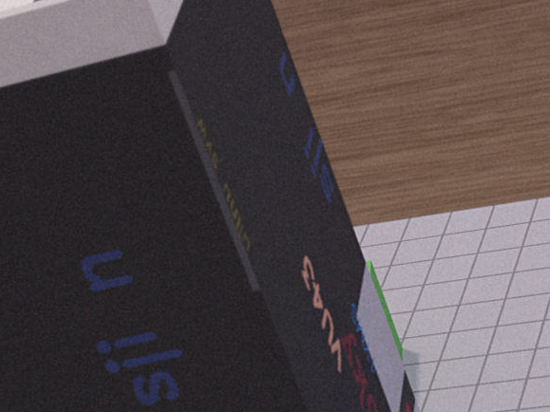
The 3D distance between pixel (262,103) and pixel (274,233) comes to 2.4 centimeters.
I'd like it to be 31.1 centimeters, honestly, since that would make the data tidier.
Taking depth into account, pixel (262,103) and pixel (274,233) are 2.4 centimeters apart.
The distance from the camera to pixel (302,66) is 288.1 centimeters.
